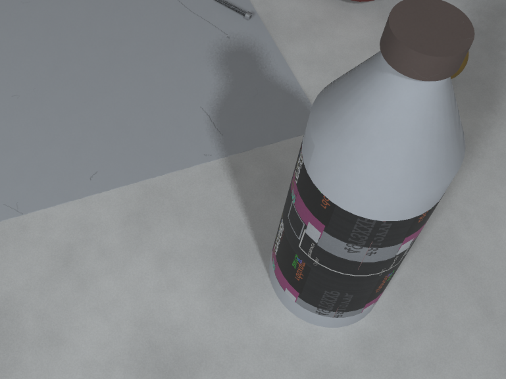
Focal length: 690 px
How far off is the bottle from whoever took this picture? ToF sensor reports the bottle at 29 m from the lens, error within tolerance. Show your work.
29 m can't be right, so I'll go by the picture.
Real span ~ 6.3 cm
Endpoints: (307, 120), (439, 200)
Apparent span = sqrt((439 - 307)**2 + (200 - 120)**2) = 154 px
Distance from the camera = focal length * real span / apparent span = 690 * 6.3 / 154 = 28.2 cm
